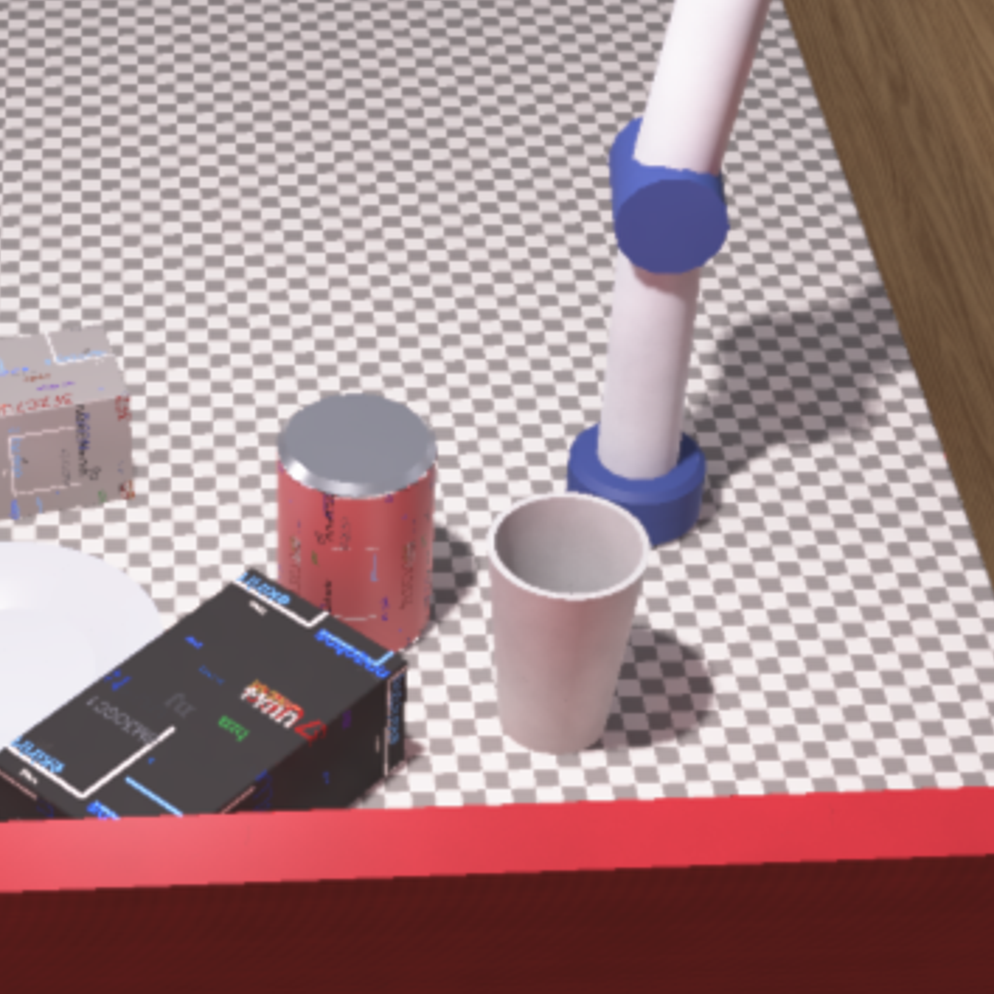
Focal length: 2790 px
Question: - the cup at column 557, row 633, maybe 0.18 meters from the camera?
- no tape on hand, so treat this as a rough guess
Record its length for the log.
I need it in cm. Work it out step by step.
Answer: Distance from the camera ~ 126.4 cm
Endpoints: (517, 741), (582, 494)
Size in pixels = sqrt((582 - 517)**2 + (741 - 494)**2) = 255 px
True size = distance from the camera * size in pixels / focal length = 126.4 * 255 / 2790 = 11.6 cm
